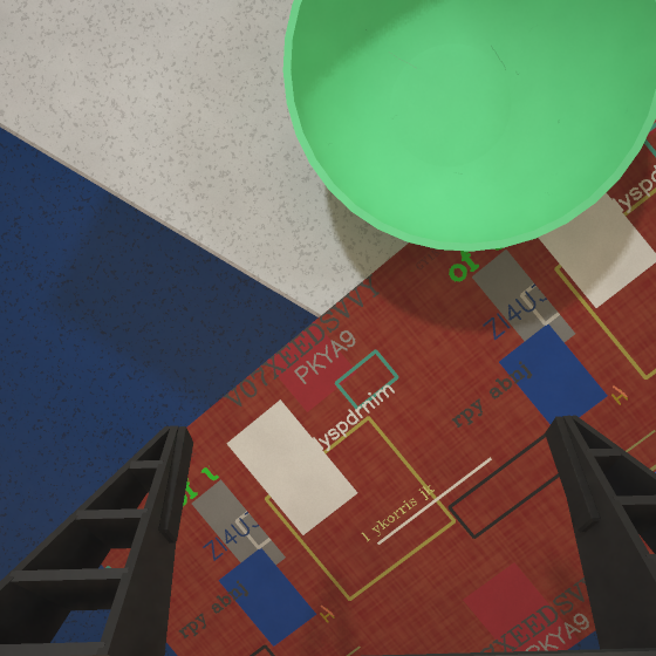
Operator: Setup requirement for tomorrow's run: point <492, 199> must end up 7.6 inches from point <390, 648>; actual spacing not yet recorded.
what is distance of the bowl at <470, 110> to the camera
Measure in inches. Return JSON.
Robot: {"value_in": 8.9}
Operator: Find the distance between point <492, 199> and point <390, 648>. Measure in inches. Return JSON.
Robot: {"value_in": 9}
